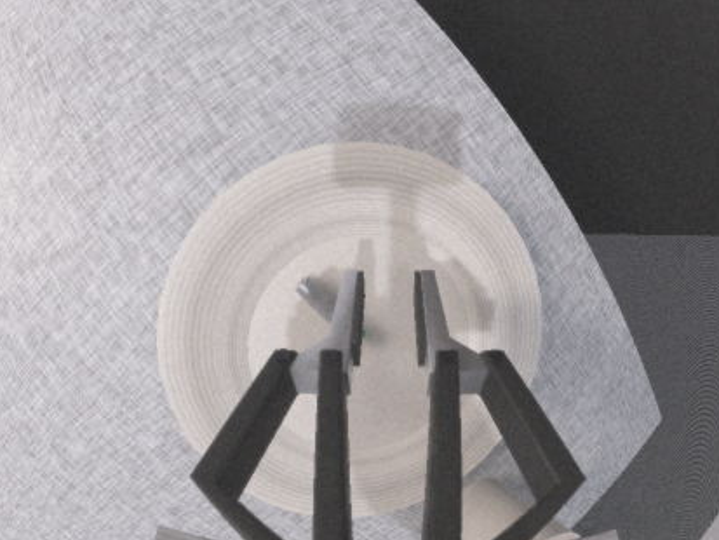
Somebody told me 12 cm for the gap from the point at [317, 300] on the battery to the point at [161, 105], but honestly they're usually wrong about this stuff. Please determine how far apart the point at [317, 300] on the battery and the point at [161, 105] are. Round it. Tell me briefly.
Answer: Around 14 cm.
